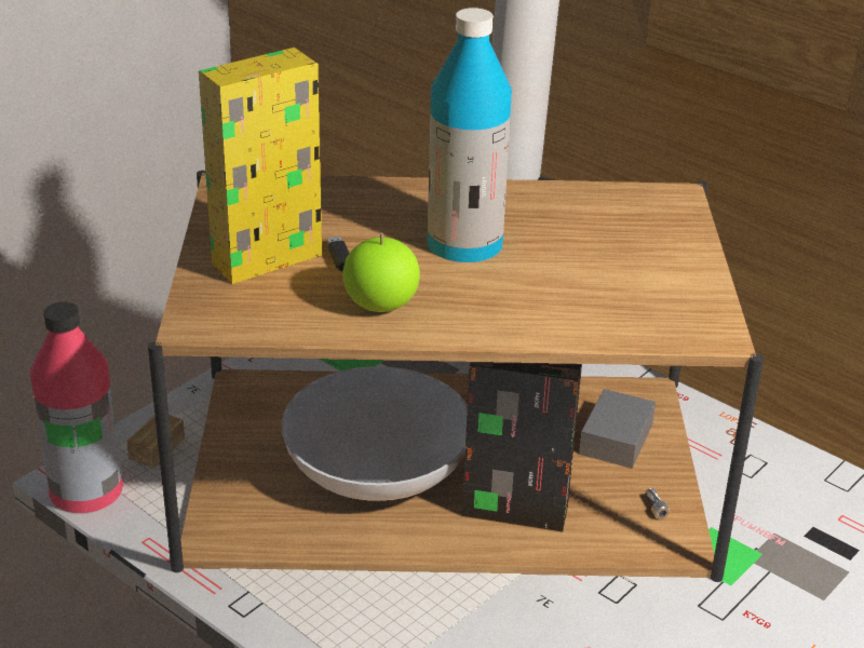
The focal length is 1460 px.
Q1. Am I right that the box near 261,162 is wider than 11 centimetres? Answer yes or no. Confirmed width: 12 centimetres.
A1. Yes

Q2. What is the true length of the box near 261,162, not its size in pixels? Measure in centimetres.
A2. 23 centimetres

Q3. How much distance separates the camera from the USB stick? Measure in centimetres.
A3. 159 centimetres

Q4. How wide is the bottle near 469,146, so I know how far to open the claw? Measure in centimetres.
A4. 8 centimetres

